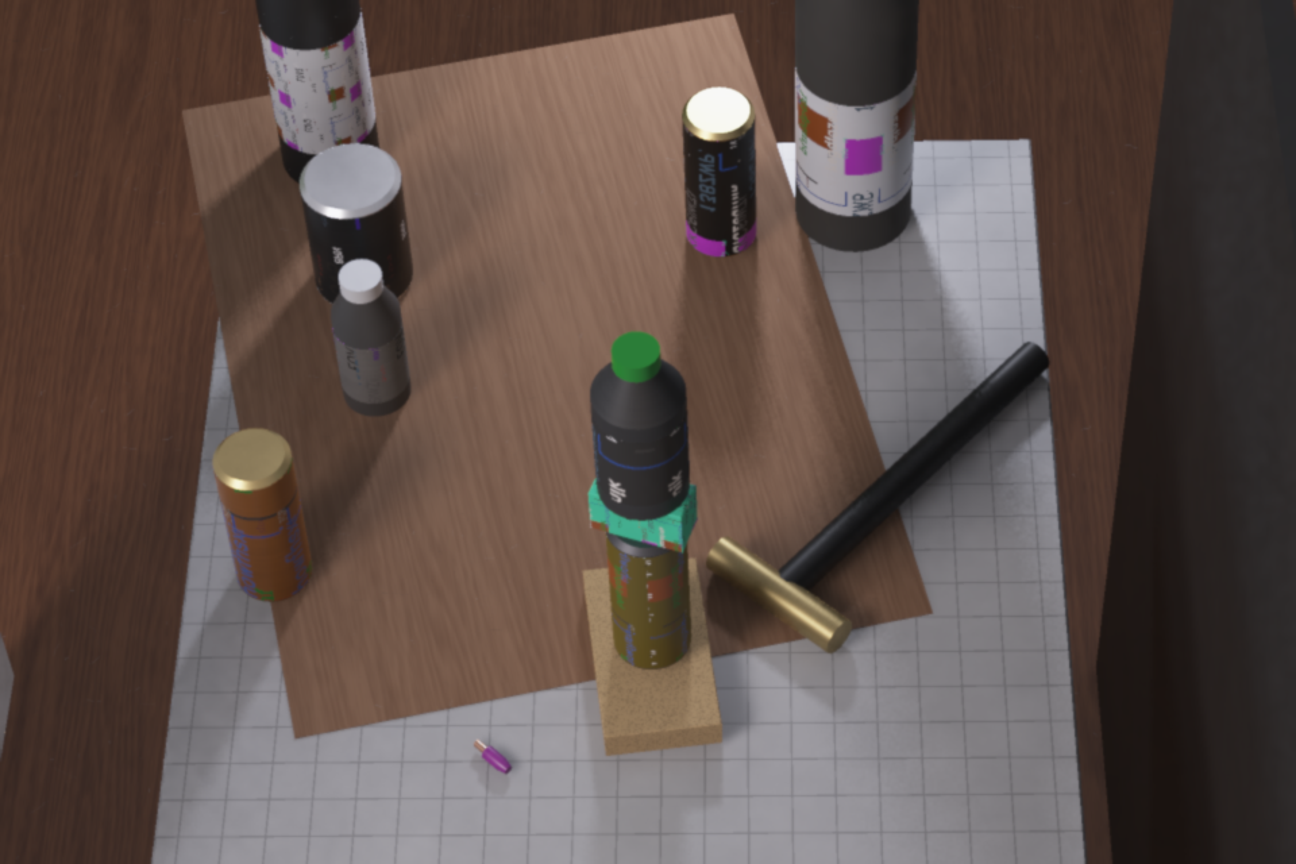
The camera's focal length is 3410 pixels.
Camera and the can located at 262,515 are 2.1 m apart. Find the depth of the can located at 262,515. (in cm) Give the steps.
Depth ≈ 210.0 cm (your figure)
There's nothing to calculate: the depth is 210.0 cm.
